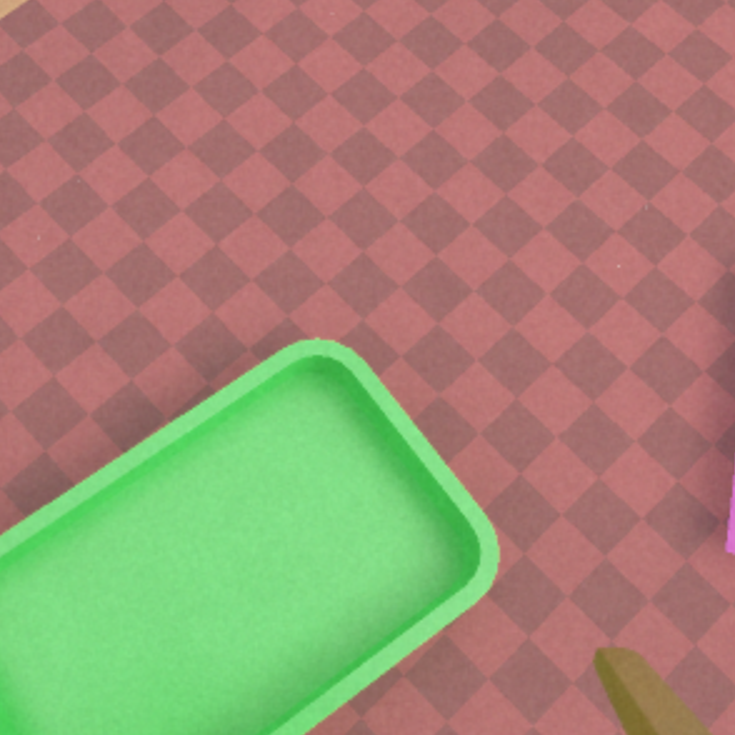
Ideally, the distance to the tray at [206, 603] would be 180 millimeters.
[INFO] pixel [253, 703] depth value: 215 millimeters
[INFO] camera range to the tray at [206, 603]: 223 millimeters
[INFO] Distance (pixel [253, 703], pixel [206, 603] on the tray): 37 millimeters
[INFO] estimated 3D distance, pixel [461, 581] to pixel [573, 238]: 149 millimeters
